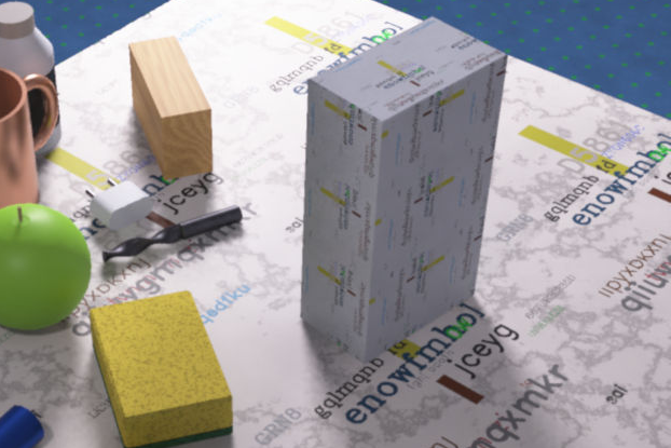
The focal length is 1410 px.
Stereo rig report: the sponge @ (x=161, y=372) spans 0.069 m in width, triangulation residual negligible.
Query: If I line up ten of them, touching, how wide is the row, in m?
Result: That would be 0.69 m.
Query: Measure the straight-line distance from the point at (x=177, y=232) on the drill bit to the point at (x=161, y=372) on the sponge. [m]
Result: Straight line: 0.165 m.
